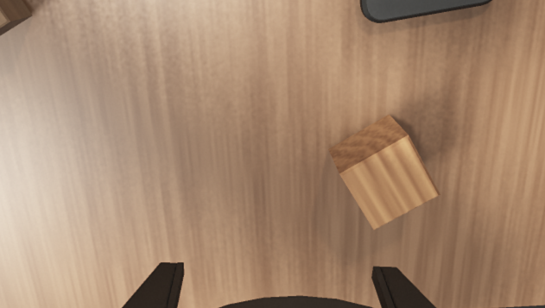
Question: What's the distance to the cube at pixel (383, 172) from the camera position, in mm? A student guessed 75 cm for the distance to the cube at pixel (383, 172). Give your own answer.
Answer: Close to 255 mm.

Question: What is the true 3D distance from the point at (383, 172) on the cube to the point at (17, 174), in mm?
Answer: It's about 204 mm.

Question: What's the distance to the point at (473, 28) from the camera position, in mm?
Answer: Roughly 270 mm.

